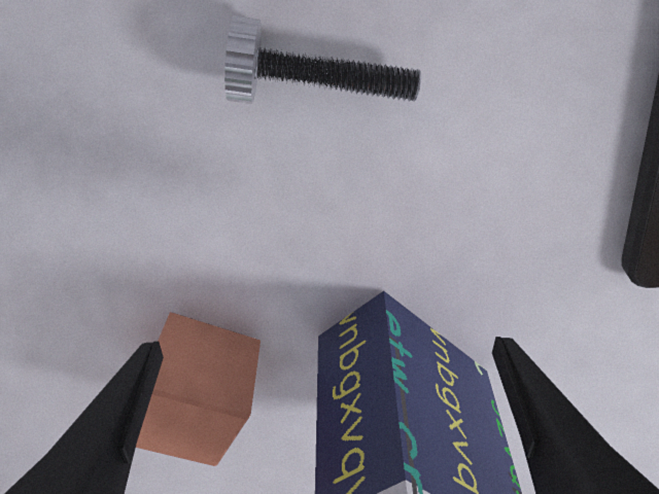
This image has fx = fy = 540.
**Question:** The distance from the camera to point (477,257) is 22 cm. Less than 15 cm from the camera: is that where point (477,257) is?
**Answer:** no

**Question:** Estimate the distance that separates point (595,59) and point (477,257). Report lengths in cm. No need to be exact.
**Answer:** approx. 8 cm

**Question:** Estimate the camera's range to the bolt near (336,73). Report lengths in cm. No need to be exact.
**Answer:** approx. 16 cm

